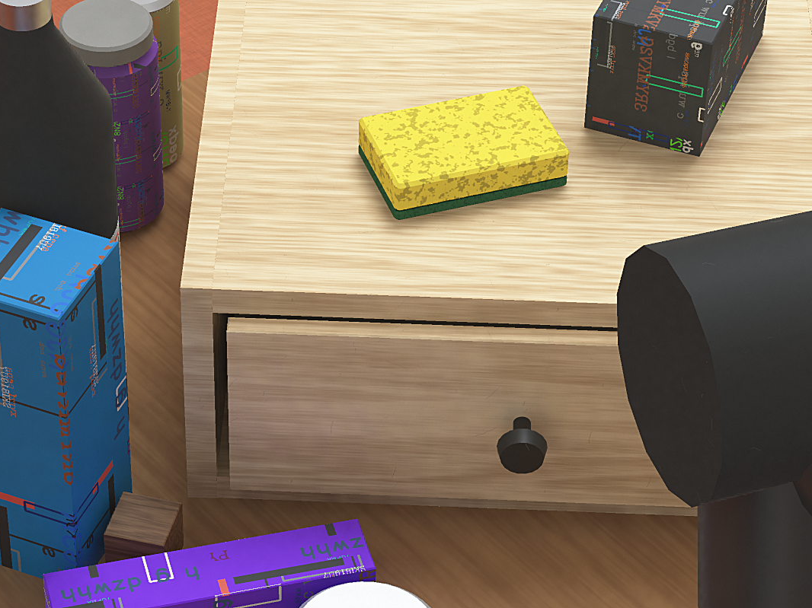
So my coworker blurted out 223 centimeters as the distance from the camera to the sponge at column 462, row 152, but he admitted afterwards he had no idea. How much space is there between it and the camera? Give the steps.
Real size ≈ 10.8 cm
Edge pixels: (368, 171), (556, 132)
Size in the image = sqrt((556 - 368)^2 + (171 - 132)^2) = 192 px
Focal length ≈ 2850 px
Distance = focal length * real size / size in the image = 2850 * 10.8 / 192 = 160.3 cm
